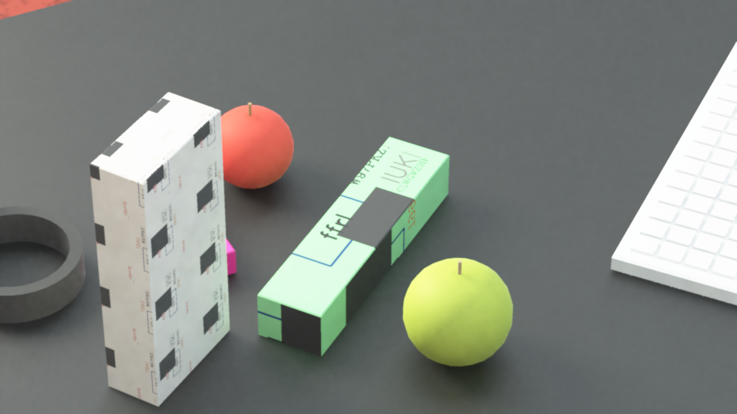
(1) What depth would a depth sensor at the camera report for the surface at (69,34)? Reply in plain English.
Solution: It's 1.81 metres away.
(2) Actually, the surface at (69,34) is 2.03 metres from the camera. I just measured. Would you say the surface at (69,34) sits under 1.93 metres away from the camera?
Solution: no
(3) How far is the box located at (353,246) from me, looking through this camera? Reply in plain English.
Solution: Depth: 1.75 metres.
